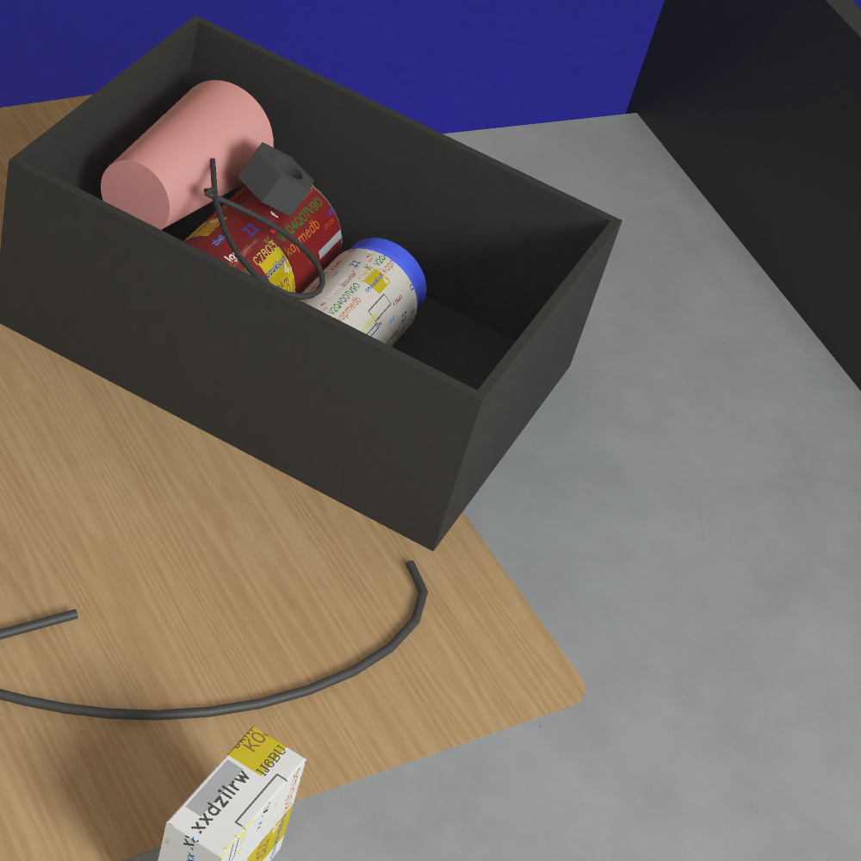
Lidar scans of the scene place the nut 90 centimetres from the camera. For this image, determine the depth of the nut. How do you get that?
Distance = 90.0 cm (from the question)
Answer: 90.0 cm
